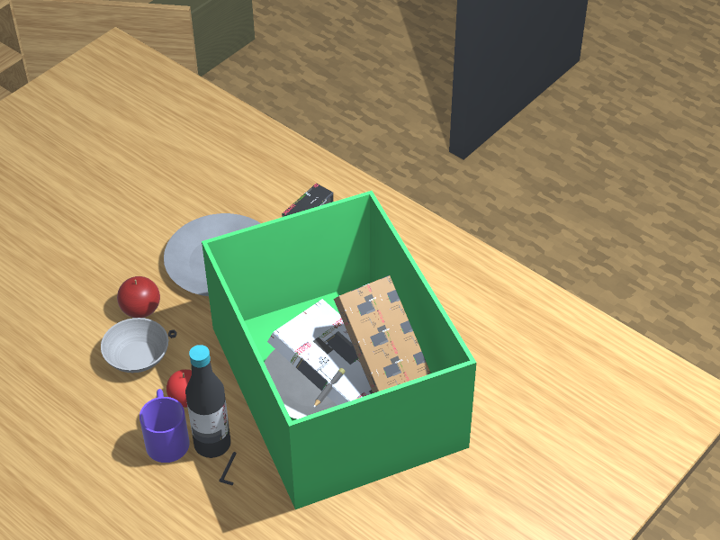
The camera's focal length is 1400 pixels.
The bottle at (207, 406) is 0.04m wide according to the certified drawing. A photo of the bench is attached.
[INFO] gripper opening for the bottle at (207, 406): 0.04m
